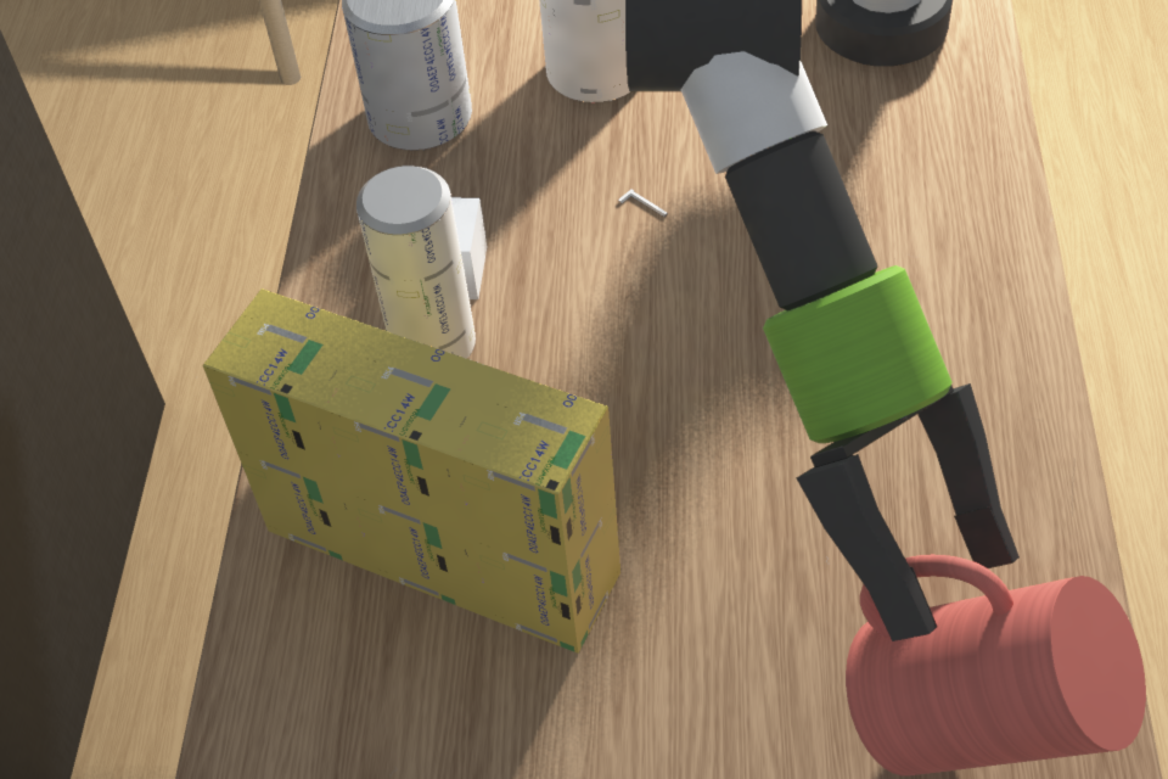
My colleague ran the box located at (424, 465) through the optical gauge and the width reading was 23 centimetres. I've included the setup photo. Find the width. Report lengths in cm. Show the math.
Real size ≈ 23.0 cm (as stated)
There's nothing to calculate: the width is 23.0 cm.
